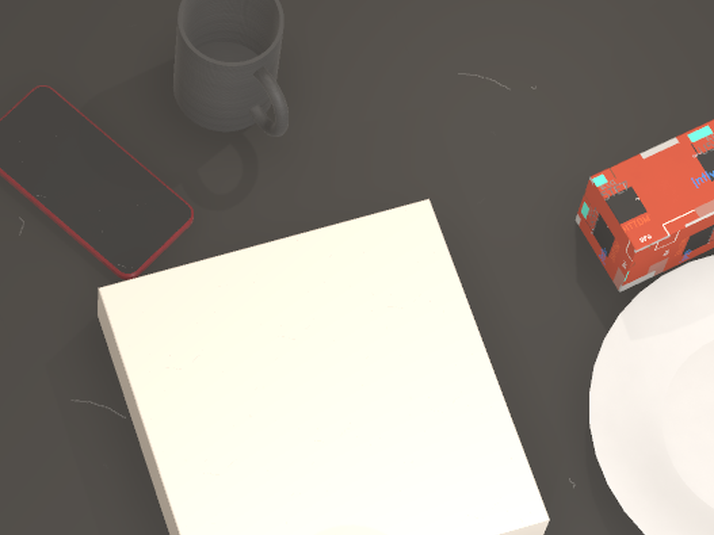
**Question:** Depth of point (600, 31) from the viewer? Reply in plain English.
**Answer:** The range from the camera to point (600, 31) is 2.45m.

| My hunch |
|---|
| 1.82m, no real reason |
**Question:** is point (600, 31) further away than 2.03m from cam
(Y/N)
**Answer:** Y

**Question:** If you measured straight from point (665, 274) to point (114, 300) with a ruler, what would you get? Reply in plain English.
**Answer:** Measured point to point, point (665, 274) and point (114, 300) are 0.4m apart.

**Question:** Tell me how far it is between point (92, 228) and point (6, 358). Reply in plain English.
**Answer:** Measured in 3D, the distance from point (92, 228) to point (6, 358) is 0.12m.

